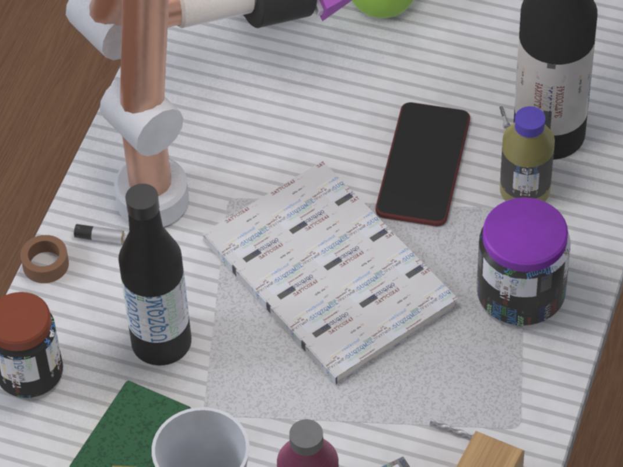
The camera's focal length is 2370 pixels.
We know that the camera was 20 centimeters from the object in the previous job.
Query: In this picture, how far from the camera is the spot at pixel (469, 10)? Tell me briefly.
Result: The spot at pixel (469, 10) sits about 260 centimeters away.
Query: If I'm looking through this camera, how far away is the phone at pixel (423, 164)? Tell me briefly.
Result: Depth: 246 centimeters.
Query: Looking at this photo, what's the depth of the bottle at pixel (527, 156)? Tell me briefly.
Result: Looks like 237 centimeters.
